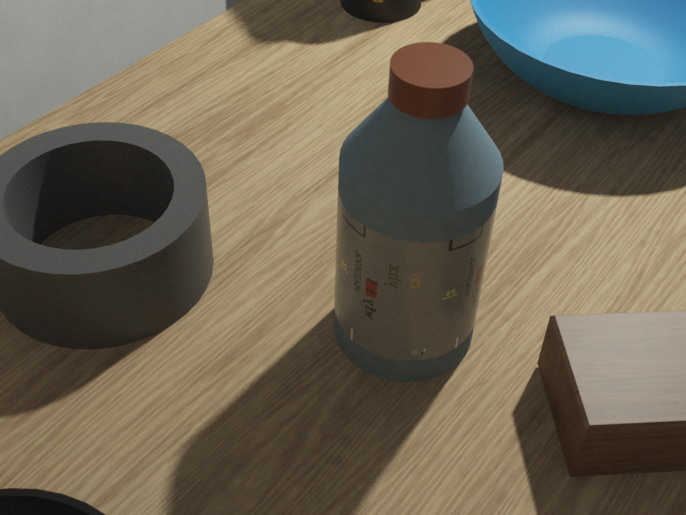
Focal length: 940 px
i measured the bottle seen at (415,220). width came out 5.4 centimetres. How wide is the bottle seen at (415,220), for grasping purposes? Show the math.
Real span ≈ 5.4 cm (given)
No estimate is needed, so the answer is 5.4 cm.
